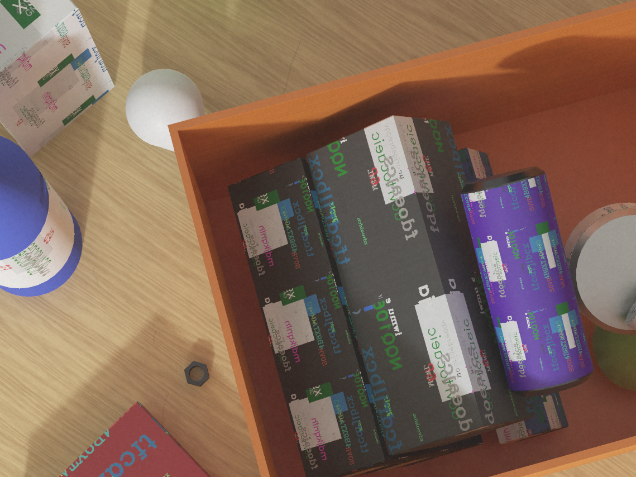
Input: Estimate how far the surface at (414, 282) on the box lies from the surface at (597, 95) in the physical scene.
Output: Approx. 28.8 cm
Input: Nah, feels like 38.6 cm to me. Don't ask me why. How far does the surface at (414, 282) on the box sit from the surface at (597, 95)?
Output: Approx. 28.8 cm
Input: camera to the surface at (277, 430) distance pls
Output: Approx. 123.7 cm
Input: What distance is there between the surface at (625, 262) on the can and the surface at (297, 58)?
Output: Approx. 30.4 cm
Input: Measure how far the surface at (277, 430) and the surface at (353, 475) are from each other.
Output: Approx. 12.2 cm
